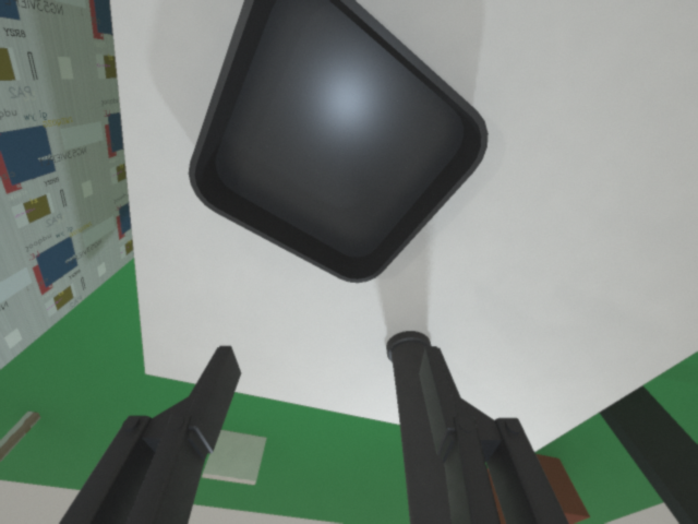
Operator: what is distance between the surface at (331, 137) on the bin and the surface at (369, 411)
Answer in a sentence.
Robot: From the surface at (331, 137) on the bin to the surface at (369, 411) it is 0.648 m.
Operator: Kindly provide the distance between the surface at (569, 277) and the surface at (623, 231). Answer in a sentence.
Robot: The segment joining the surface at (569, 277) and the surface at (623, 231) has a length of 0.096 m.
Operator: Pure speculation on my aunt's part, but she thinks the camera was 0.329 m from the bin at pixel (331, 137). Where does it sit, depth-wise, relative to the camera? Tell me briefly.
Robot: The bin at pixel (331, 137) sits 0.35 m from the camera.
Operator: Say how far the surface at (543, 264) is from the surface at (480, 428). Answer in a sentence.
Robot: The Euclidean distance from the surface at (543, 264) to the surface at (480, 428) measures 0.458 m.
